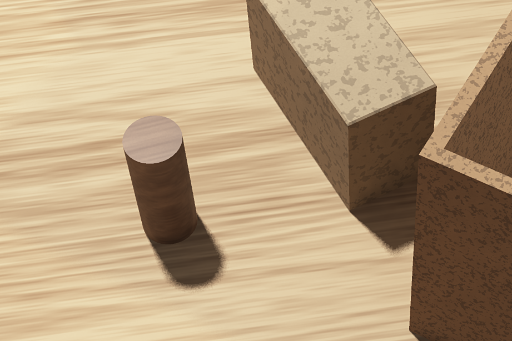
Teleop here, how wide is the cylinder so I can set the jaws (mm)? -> 22 mm.
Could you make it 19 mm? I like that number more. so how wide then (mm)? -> 22 mm.
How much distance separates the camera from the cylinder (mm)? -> 524 mm.
